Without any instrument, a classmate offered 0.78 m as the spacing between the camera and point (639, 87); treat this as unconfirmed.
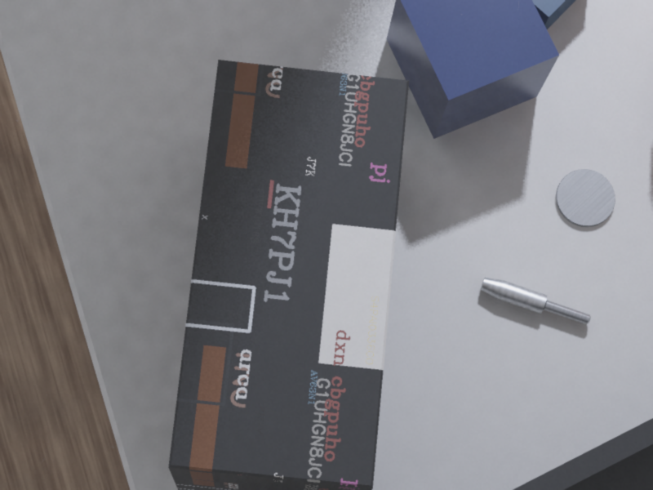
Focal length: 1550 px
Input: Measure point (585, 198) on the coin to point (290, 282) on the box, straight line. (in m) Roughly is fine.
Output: 0.15 m
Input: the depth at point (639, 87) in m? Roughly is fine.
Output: 0.61 m
